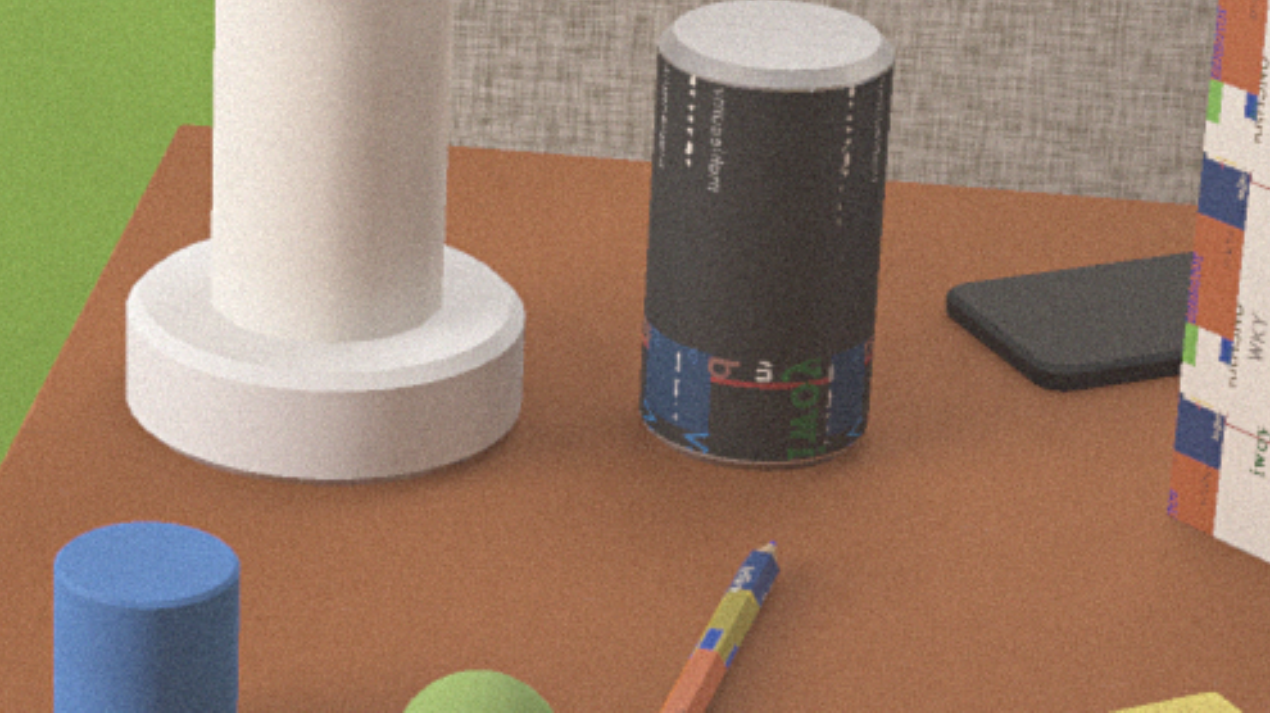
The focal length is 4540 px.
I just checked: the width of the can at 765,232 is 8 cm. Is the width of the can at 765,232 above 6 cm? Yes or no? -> Yes.
